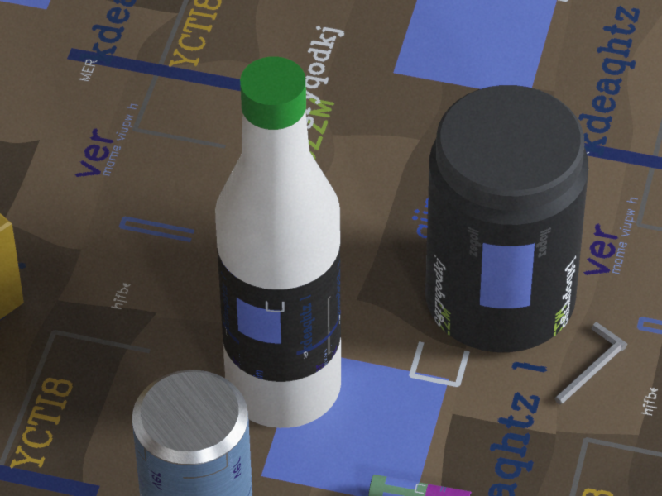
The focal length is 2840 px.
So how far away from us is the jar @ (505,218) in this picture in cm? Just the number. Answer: 139
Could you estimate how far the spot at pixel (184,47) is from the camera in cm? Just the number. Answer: 162
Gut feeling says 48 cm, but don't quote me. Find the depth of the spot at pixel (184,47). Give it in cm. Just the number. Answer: 162
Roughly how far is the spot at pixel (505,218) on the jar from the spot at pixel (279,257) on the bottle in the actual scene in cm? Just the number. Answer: 12
